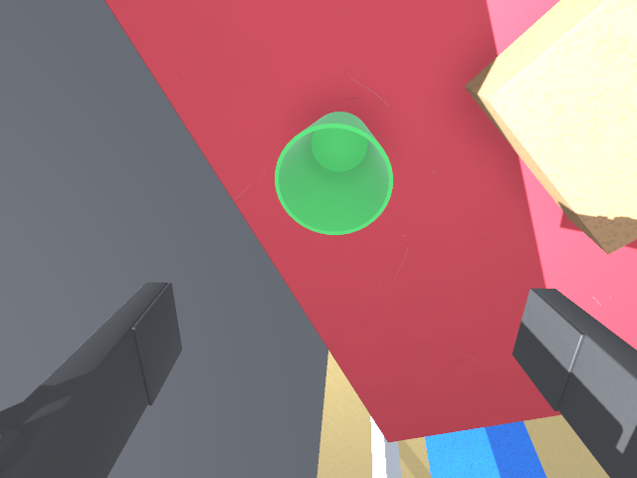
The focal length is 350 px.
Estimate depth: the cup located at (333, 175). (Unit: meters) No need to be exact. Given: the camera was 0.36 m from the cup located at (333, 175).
0.36 m
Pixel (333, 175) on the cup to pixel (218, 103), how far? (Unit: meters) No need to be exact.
about 0.13 m
